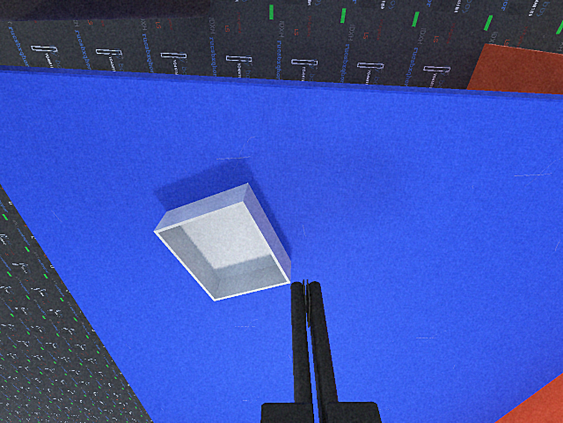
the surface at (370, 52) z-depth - 87cm.
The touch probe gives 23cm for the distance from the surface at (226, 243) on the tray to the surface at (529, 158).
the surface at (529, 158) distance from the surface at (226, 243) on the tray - 23cm.
